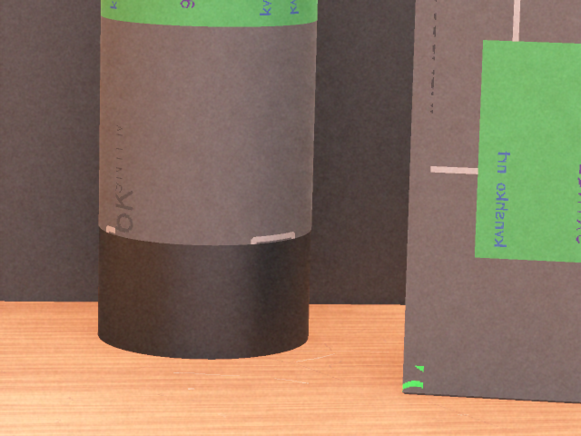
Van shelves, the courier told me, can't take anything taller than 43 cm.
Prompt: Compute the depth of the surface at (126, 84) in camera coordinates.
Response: About 77.6 cm from the camera.

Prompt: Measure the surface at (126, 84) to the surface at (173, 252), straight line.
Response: They're about 5.9 cm apart.

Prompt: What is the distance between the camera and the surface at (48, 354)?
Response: Somewhere near 78.3 cm.

